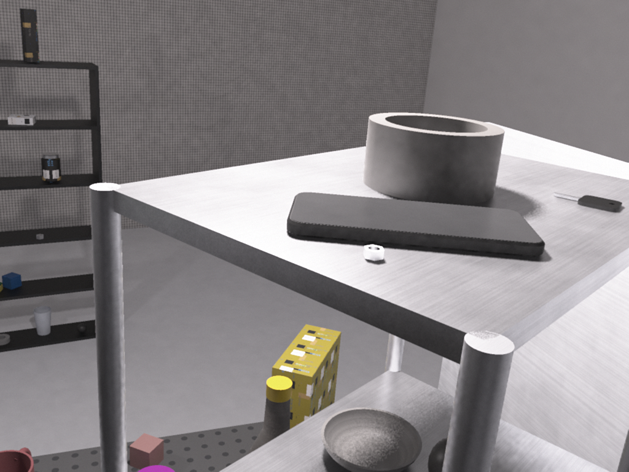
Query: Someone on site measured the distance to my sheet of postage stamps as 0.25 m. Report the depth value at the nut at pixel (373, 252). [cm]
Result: About 32.7 centimetres
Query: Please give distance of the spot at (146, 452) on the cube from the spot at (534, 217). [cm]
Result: About 79.8 centimetres
